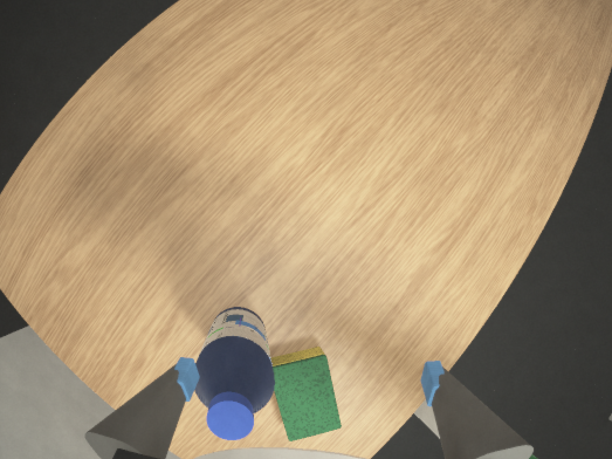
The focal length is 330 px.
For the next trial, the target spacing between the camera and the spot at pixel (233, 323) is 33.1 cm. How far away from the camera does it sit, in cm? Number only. 29.8
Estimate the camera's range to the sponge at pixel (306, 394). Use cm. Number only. 35.1
